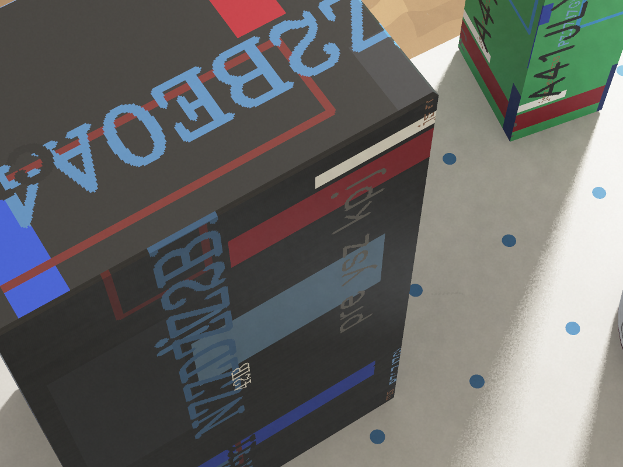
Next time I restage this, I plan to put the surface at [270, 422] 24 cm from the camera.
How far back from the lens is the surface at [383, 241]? About 28.8 cm from the camera.
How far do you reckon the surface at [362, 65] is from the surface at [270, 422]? Around 12.6 cm, point to point.
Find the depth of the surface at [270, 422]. 34.3 cm from the camera.
